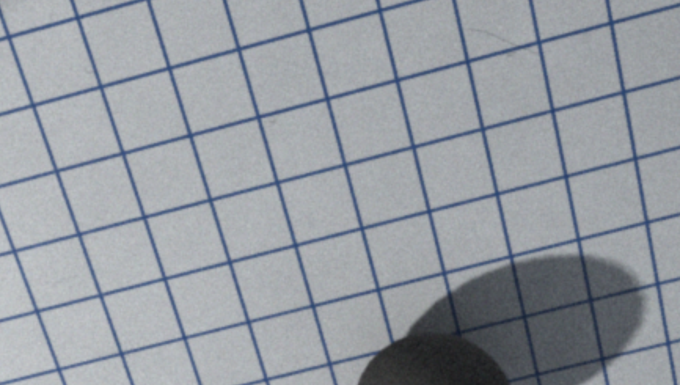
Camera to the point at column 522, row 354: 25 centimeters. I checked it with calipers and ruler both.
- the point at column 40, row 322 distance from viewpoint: 24 centimeters
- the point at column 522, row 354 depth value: 25 centimeters
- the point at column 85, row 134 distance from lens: 23 centimeters
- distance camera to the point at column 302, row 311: 24 centimeters
